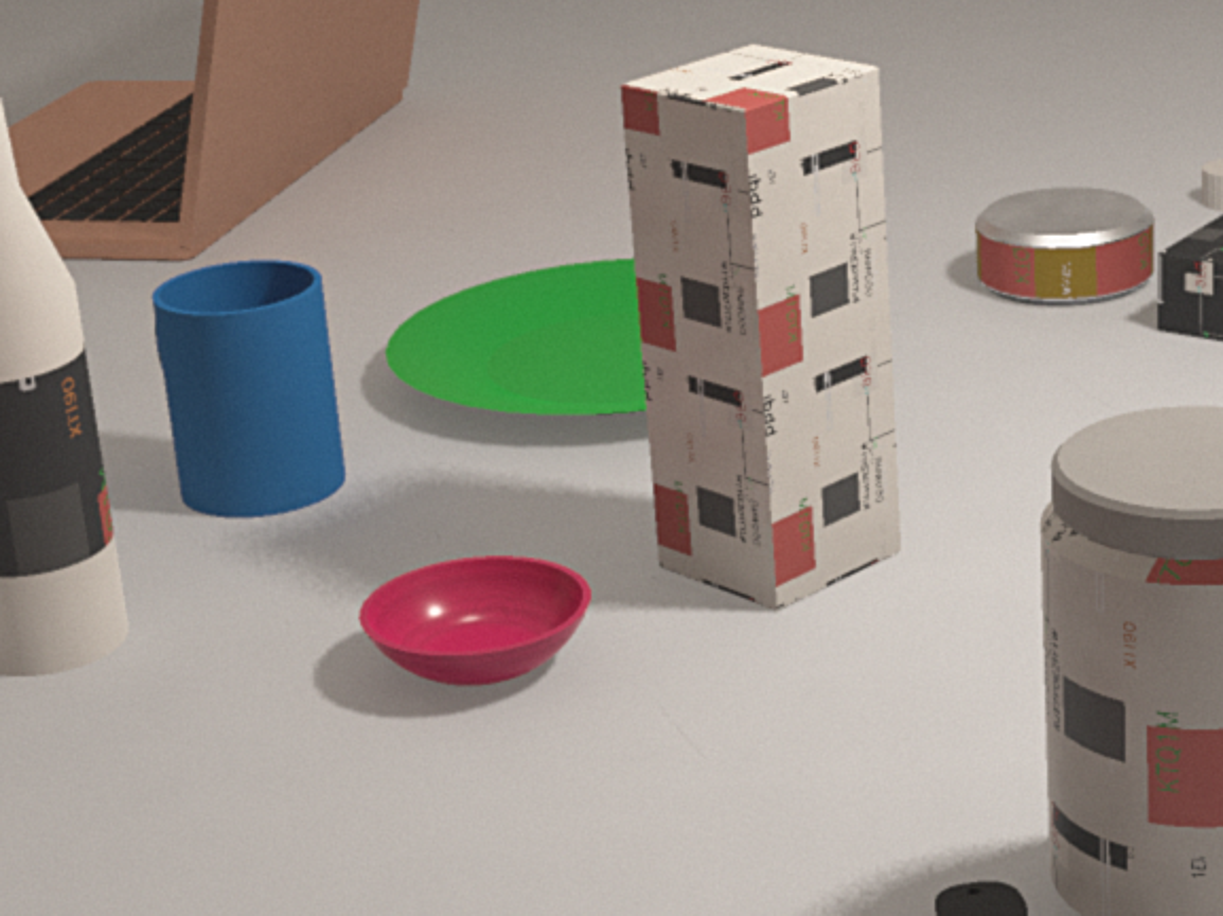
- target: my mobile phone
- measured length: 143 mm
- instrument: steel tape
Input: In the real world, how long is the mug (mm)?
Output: 112 mm.
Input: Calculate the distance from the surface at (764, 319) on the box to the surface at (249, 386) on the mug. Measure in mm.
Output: 249 mm.
